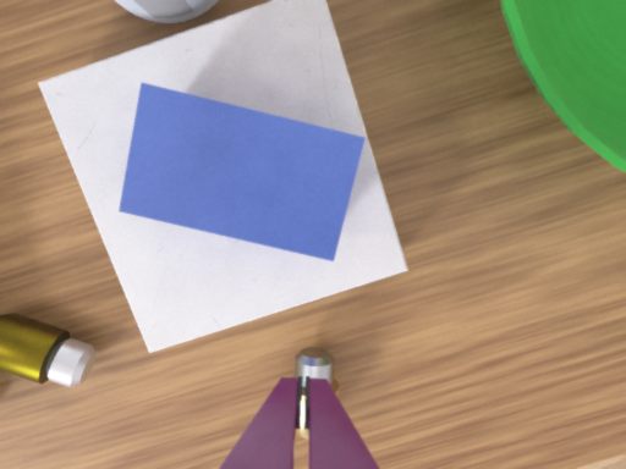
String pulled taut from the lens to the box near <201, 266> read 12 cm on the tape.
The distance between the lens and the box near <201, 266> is 12 cm.
